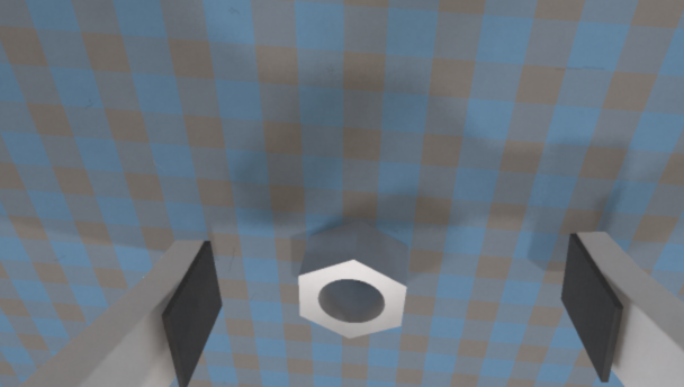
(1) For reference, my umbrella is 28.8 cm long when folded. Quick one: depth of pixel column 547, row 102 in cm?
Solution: 12.9
